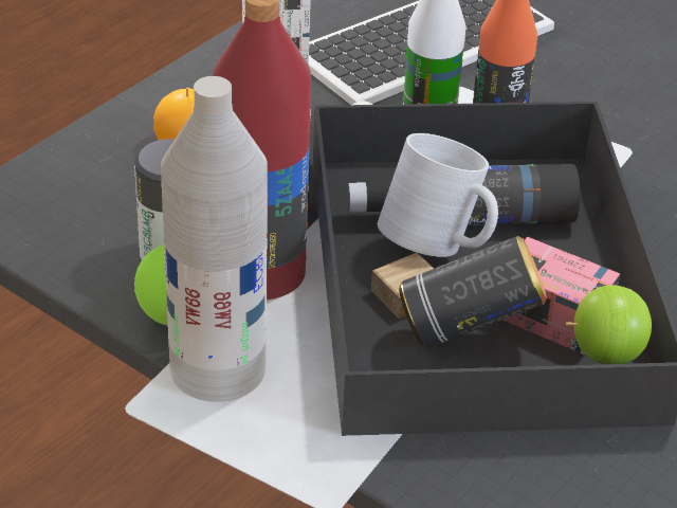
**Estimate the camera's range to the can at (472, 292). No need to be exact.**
~5 feet.

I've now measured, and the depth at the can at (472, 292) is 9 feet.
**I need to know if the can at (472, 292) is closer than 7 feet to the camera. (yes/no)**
No.

